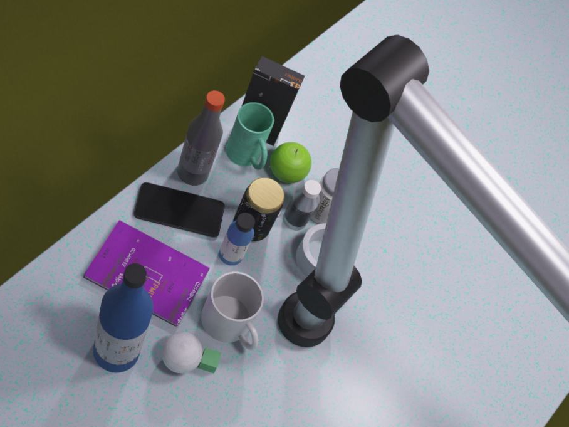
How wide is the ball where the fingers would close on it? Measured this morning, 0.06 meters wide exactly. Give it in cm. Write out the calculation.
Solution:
Real span = 6.0 cm (your figure)
Answer: 6.0 cm
